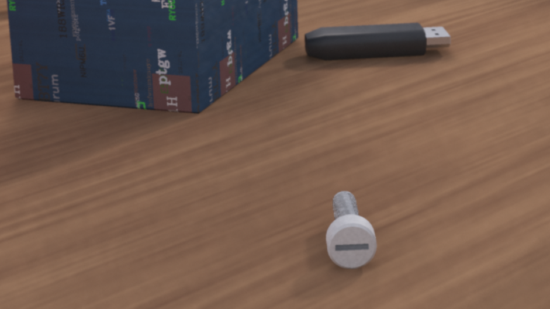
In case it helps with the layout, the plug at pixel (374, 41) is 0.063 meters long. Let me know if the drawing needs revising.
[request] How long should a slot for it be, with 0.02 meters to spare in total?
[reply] 0.083 meters.
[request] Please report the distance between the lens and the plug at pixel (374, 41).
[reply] 0.609 meters.
